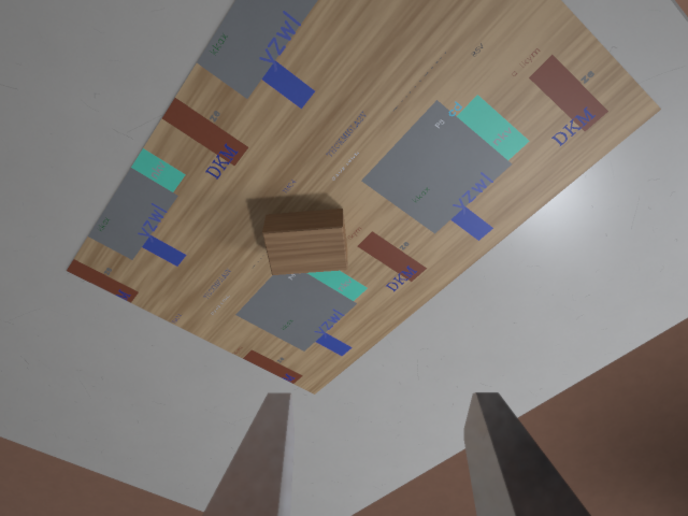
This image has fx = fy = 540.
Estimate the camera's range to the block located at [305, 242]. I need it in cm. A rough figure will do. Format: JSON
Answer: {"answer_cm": 42}
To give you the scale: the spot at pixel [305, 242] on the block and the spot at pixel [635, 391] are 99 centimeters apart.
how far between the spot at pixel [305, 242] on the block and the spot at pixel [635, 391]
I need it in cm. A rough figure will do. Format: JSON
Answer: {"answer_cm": 99}
